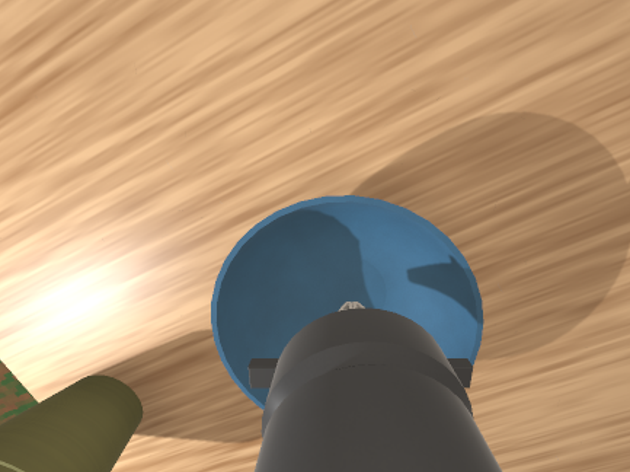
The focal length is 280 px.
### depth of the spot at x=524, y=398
7.8 inches.

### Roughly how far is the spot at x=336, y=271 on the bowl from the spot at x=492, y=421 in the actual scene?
6.9 inches.

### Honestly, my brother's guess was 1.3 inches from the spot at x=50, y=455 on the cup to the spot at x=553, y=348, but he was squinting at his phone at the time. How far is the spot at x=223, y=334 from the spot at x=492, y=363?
7.5 inches.

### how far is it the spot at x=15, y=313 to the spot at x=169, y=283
5.3 inches.

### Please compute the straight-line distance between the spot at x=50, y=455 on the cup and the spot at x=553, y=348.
13.1 inches.

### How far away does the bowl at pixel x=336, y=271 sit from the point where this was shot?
7.5 inches.

